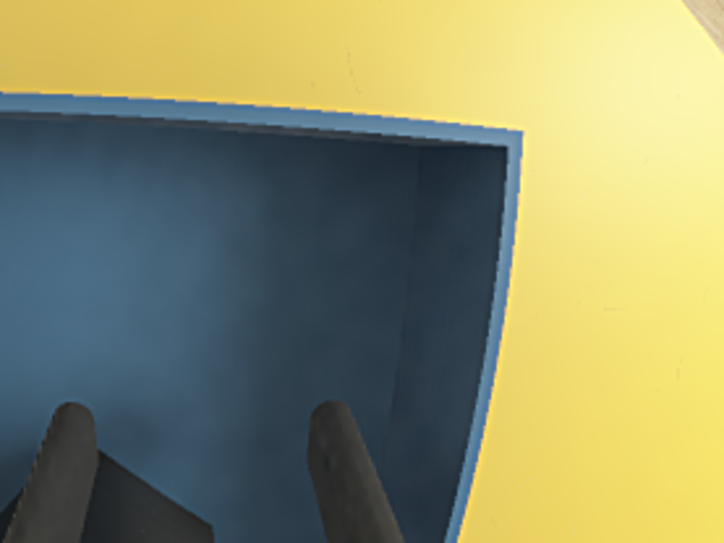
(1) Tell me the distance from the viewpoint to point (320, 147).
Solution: ~5.7 in
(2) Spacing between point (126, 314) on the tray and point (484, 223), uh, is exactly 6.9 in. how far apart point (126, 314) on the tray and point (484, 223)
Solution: 6.9 in
